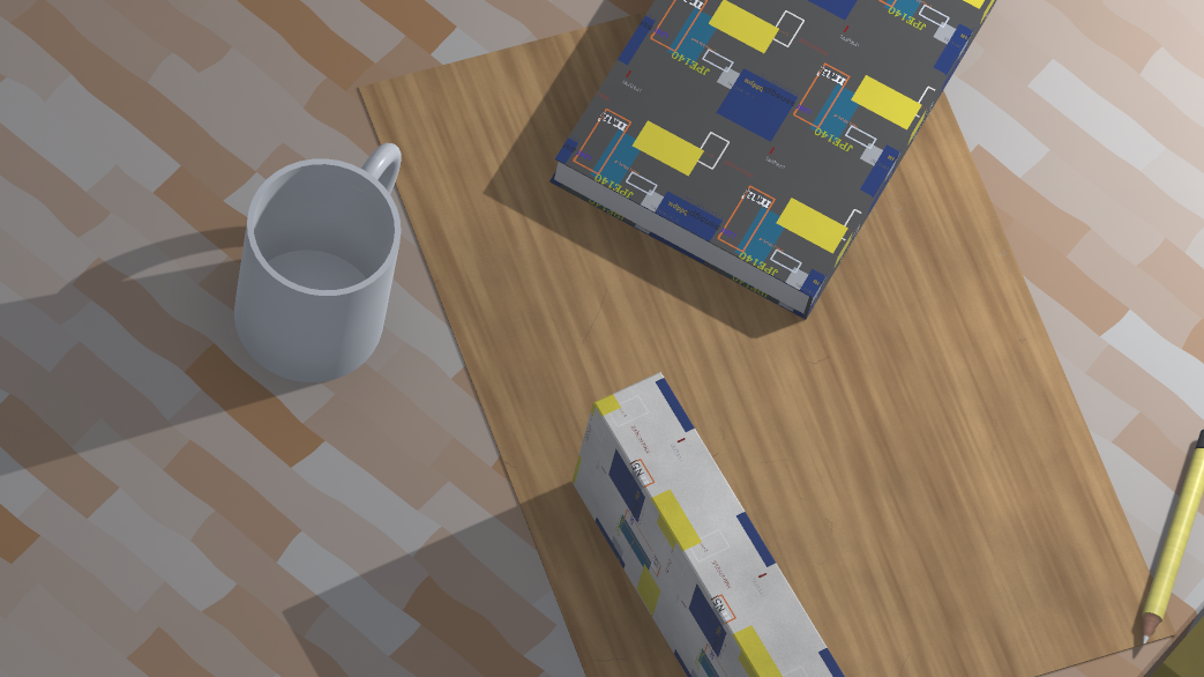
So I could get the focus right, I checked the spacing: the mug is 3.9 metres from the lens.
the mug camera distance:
3.9 metres
